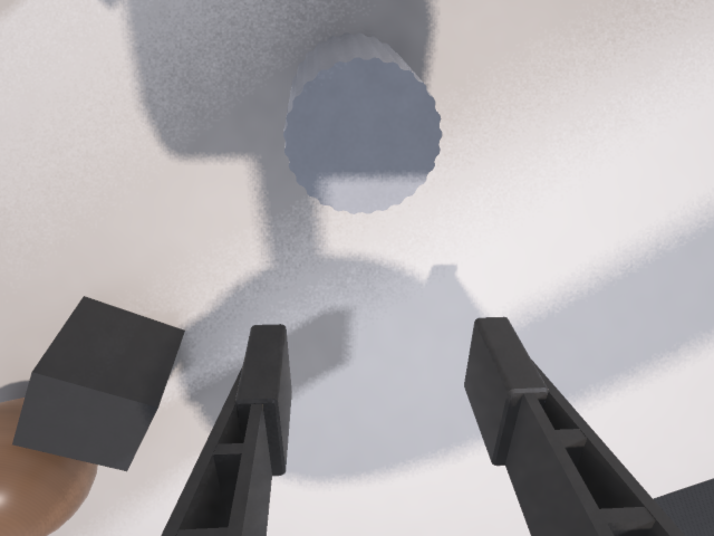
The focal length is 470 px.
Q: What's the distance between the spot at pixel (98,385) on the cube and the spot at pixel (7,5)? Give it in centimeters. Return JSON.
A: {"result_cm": 8}
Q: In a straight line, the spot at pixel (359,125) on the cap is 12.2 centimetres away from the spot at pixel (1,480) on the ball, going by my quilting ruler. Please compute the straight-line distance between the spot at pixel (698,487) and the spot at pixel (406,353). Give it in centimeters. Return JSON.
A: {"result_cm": 224.7}
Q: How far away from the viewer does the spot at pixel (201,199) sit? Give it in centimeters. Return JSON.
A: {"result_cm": 11.2}
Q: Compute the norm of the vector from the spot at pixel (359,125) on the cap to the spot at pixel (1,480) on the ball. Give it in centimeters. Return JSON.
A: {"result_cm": 12.2}
